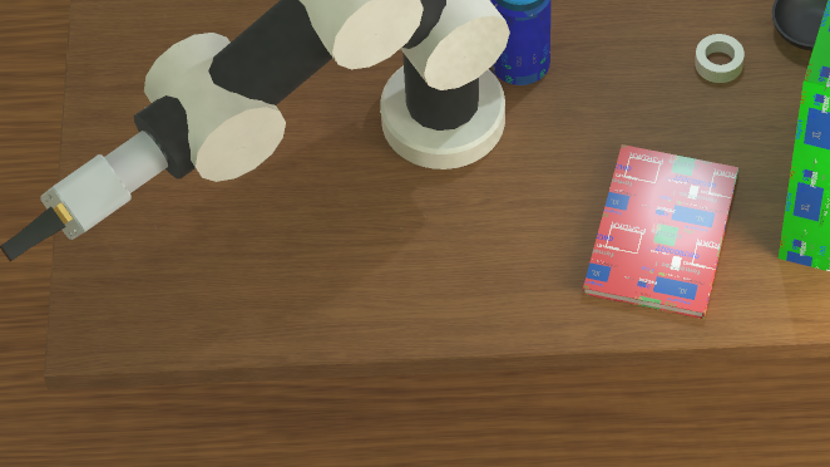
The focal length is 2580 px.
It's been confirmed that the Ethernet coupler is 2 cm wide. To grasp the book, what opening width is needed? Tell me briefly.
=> Approximately 12 cm.
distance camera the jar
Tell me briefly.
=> It's roughly 266 cm from the lens.
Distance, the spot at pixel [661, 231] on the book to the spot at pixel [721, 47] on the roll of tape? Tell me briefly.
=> About 25 cm.
